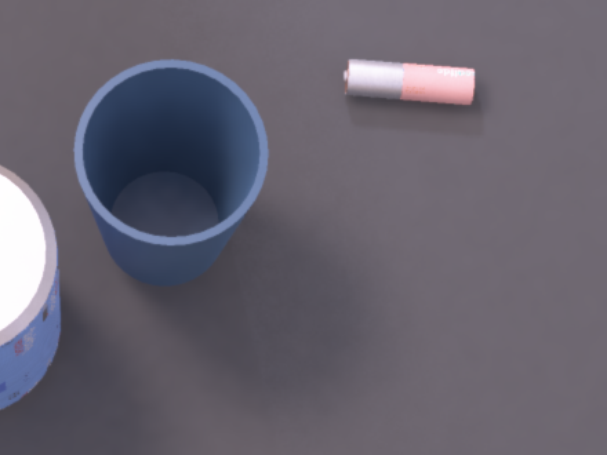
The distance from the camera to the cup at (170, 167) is 105 cm.
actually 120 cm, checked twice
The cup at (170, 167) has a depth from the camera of 120 cm.
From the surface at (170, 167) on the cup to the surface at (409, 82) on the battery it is 11 cm.
